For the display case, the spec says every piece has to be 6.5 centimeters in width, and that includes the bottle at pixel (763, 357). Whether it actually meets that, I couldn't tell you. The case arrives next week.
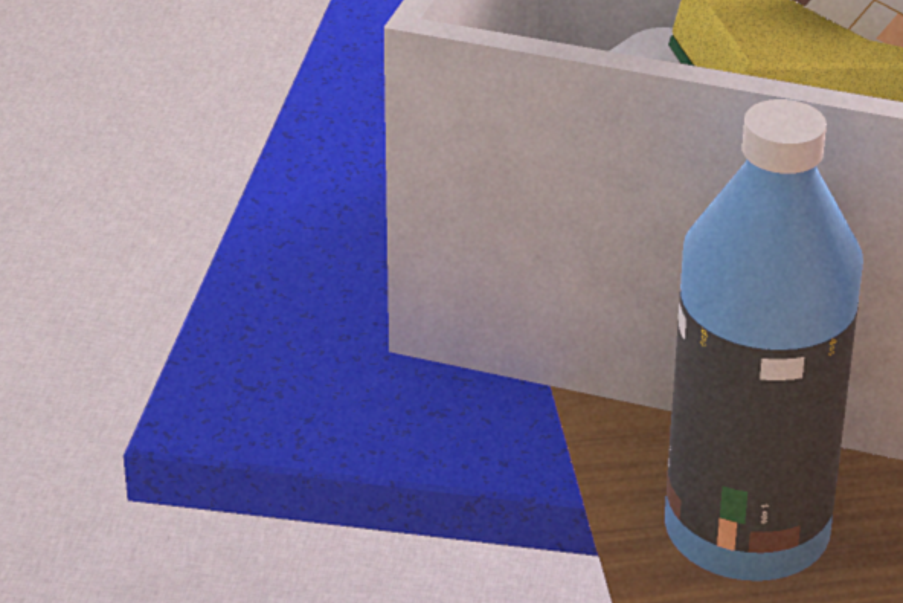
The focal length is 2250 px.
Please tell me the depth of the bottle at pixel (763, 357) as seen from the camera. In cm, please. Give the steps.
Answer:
True span ~ 6.6 cm
Opposite edges: (677, 330), (851, 349)
Apparent span = sqrt((851 - 677)**2 + (349 - 330)**2) = 175 px
Distance from the camera = focal length * true span / apparent span = 2250 * 6.6 / 175 = 84.9 cm
